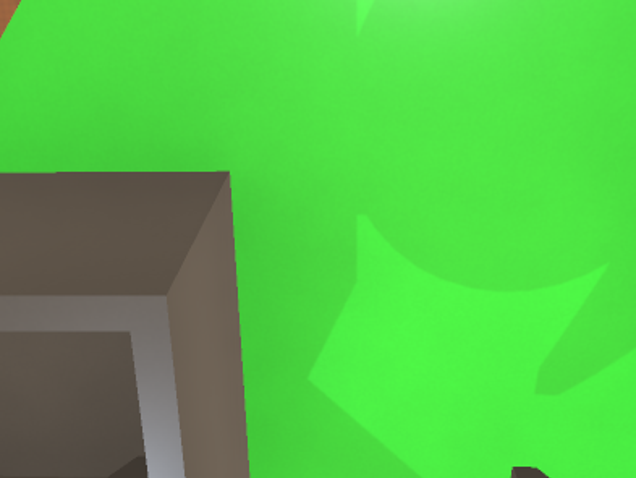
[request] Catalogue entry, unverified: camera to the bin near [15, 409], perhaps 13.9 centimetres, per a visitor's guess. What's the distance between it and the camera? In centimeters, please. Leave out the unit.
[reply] 17.2
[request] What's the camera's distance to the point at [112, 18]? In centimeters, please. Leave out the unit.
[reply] 14.2
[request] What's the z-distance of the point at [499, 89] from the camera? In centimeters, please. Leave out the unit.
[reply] 14.4
